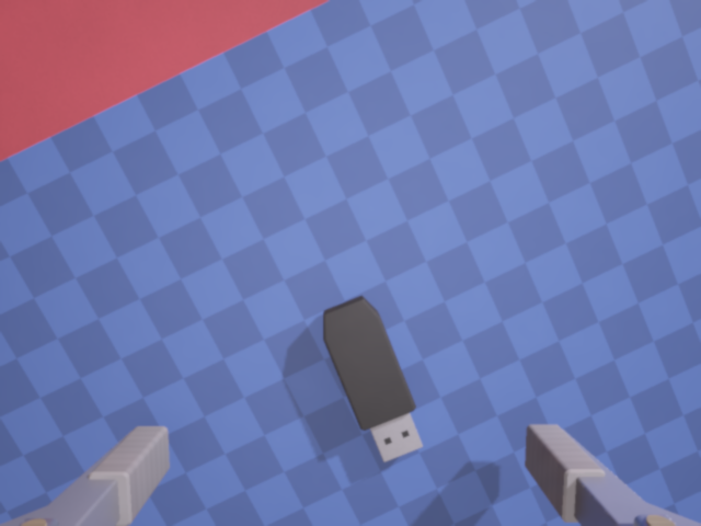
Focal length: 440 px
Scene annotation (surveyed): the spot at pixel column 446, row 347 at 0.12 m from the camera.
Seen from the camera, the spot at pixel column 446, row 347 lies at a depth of 0.12 m.
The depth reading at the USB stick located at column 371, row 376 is 0.111 m.
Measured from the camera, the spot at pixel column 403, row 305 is 0.118 m away.
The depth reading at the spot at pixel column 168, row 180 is 0.112 m.
